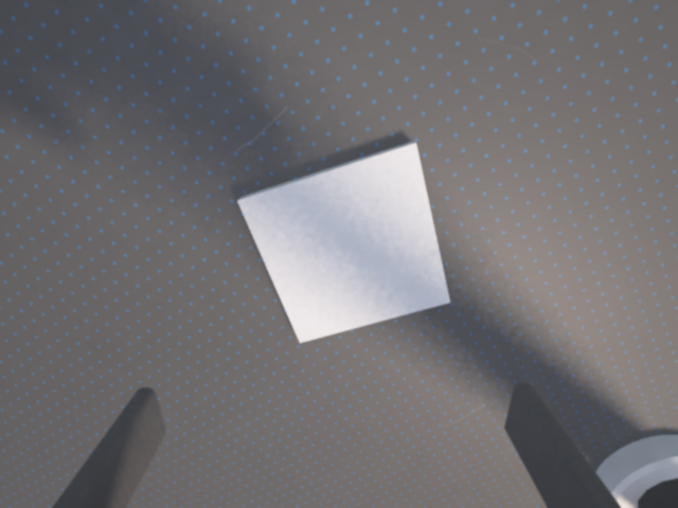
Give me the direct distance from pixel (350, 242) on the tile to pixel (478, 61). The distance from pixel (350, 242) on the tile to pixel (478, 61) is 4.2 in.
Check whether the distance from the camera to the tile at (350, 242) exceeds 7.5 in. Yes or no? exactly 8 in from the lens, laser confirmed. yes
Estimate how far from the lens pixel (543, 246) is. The distance between the lens and pixel (543, 246) is 8.5 in.
